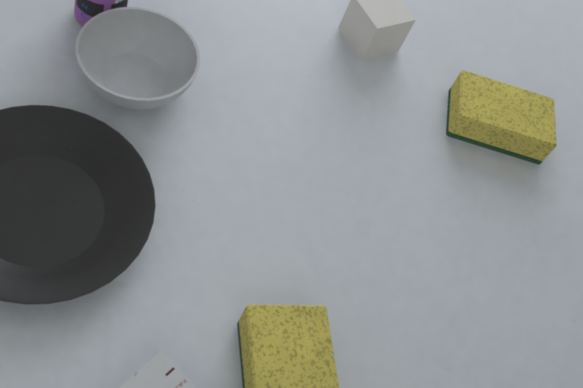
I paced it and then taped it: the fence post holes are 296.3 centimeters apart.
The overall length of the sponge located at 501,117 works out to 11.4 centimeters.
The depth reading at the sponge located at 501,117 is 85 centimeters.
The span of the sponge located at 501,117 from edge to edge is 7.5 centimeters.
